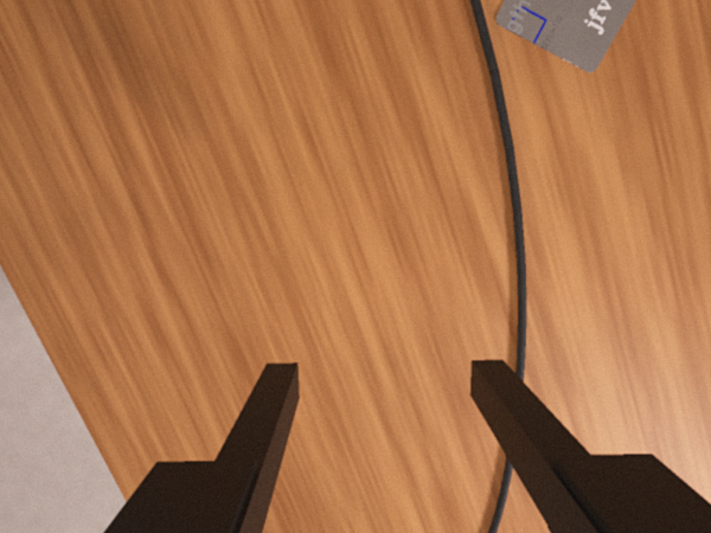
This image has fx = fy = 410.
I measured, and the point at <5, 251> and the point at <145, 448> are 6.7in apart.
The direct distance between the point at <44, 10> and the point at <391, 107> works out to 8.6in.
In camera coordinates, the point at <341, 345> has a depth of 11.1in.
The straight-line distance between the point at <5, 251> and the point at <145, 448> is 6.7in.
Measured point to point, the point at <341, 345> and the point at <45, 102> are 9.7in apart.
